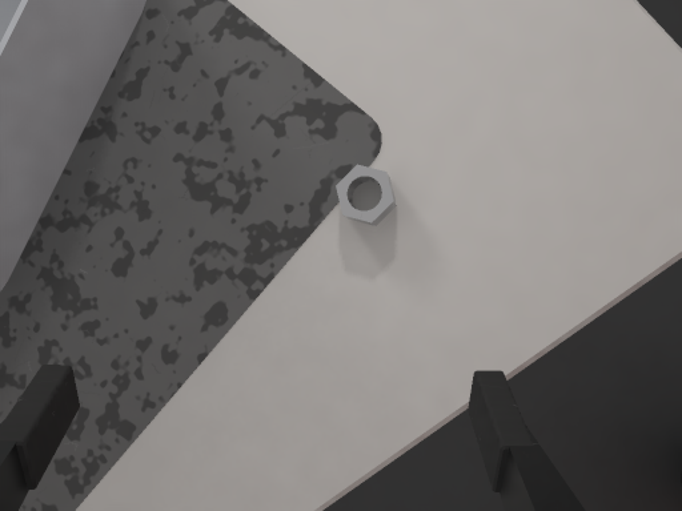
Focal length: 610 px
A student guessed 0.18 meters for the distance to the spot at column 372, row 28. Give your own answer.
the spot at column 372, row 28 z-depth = 0.238 meters
